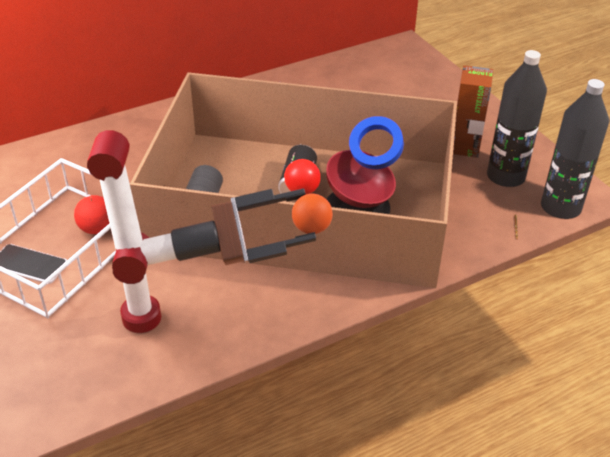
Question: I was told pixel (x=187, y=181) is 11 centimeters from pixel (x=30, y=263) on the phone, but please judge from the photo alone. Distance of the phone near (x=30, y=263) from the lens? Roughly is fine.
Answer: Roughly 168 centimeters.

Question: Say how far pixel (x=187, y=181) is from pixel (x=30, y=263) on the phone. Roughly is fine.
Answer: Approximately 39 centimeters.

